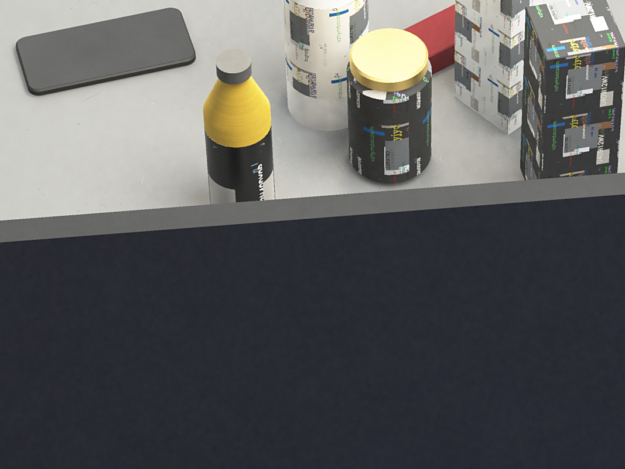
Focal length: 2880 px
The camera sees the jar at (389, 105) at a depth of 2.5 meters.
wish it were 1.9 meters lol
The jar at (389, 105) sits 2.5 meters from the camera.
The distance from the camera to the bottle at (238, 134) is 2.45 meters.
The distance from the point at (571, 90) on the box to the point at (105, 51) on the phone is 0.49 meters.
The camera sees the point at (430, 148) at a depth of 2.58 meters.
